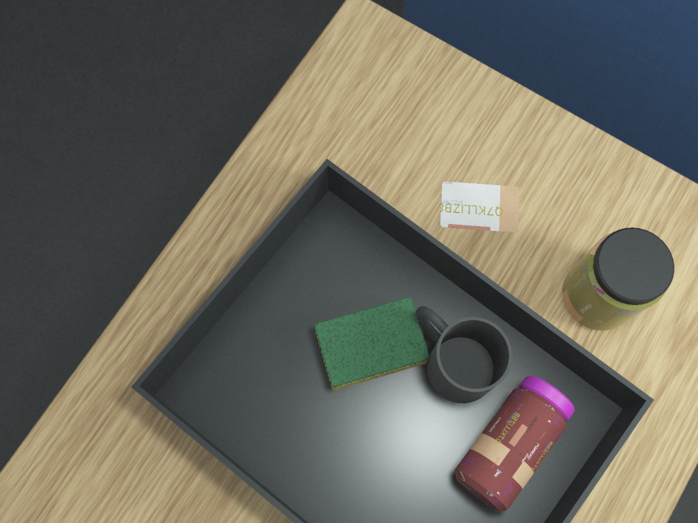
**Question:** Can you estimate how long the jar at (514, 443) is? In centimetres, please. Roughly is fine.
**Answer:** 13 cm.

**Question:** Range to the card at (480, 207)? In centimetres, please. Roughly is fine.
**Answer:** 95 cm.

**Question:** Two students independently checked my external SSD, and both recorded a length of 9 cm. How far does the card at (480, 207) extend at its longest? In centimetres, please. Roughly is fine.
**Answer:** 9 cm.

